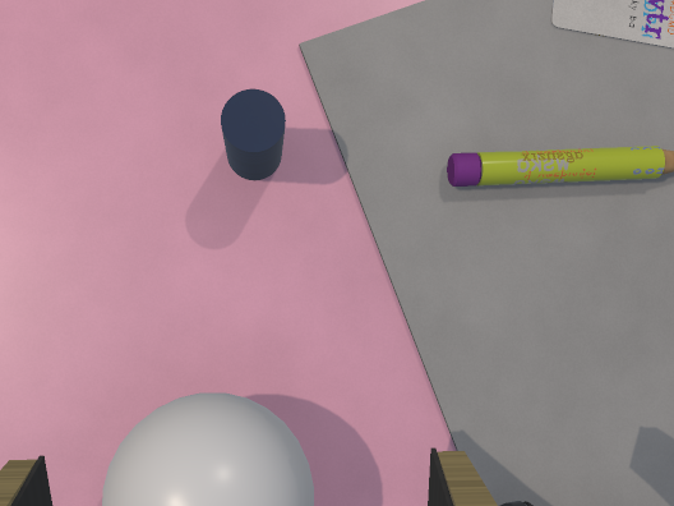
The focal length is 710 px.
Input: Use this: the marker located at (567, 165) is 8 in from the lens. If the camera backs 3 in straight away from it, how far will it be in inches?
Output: 11 in
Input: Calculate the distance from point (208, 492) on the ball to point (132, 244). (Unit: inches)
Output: Approx. 3.2 in
